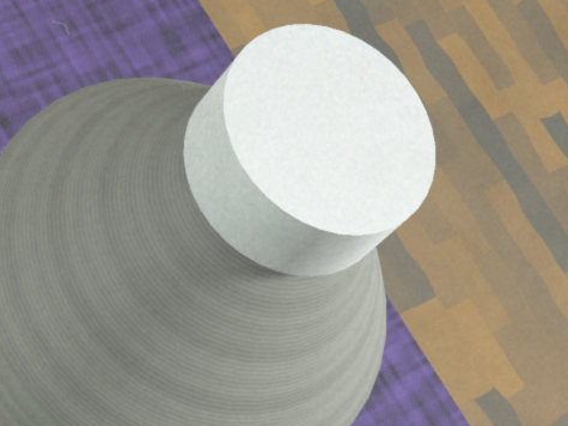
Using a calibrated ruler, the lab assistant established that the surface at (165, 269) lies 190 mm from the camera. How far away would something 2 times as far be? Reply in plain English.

Going by the figure you gave, it's 380 mm.

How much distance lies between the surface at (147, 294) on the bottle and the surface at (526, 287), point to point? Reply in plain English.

Straight line: 808 mm.

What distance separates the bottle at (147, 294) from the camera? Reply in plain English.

The camera is 191 mm from the bottle at (147, 294).

